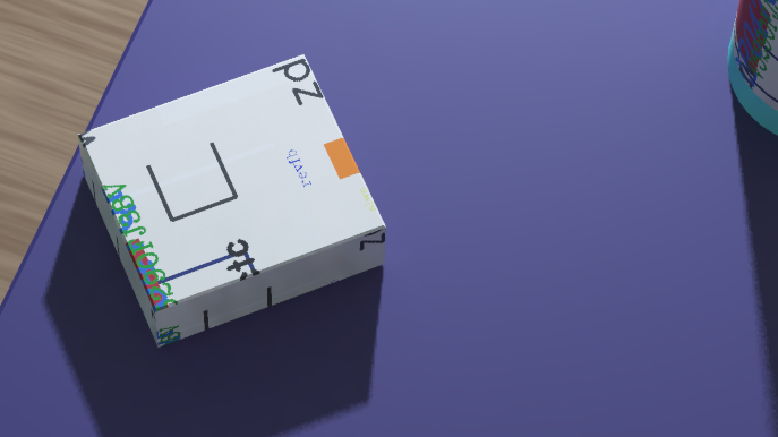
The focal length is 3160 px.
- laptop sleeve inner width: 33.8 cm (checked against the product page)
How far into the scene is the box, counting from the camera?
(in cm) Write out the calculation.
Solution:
Physical span ≈ 8.4 cm
Endpoints: (113, 242), (350, 154)
Span in the image = √((350 - 113)² + (242 - 154)²) = 253 px
Depth = focal length · physical span / span in the image = 3160 · 8.4 / 253 = 104.9 cm
